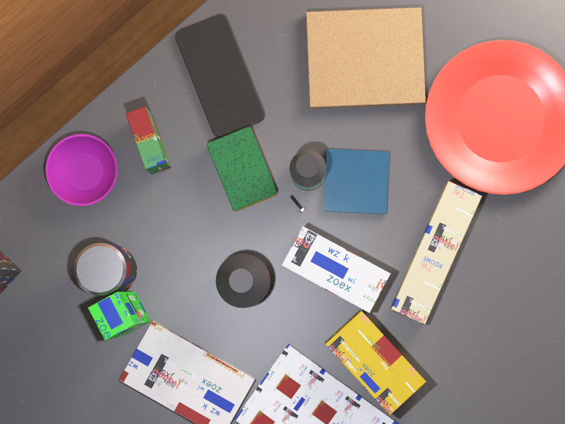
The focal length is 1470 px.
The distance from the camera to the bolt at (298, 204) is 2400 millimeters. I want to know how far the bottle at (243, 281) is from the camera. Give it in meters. Depth: 2.22 meters.
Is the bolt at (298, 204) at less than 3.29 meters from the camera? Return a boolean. true
